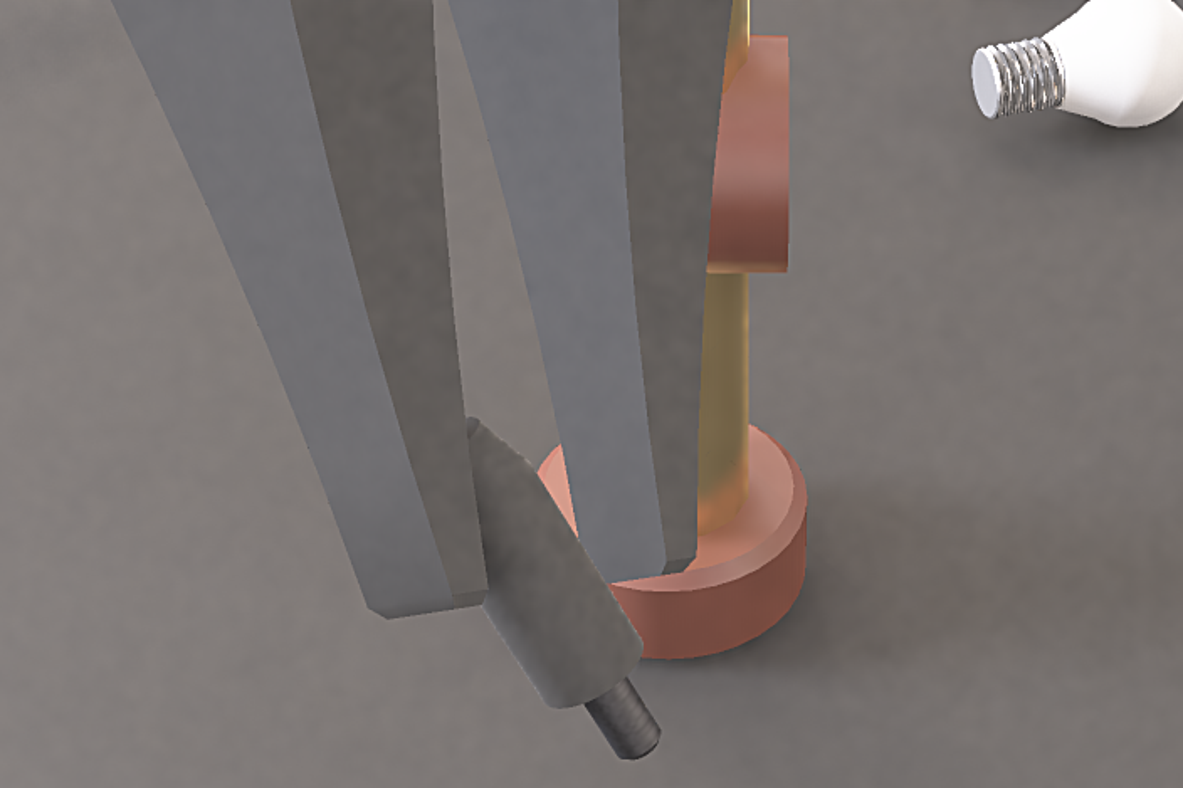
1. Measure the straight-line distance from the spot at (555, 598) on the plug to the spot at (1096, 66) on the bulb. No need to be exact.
About 0.72 m.
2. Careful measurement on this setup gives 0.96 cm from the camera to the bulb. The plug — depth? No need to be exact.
About 0.28 m.
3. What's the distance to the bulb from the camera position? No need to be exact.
I think there's been a mix-up: it looks like 0.96 m, not 0.96 cm.
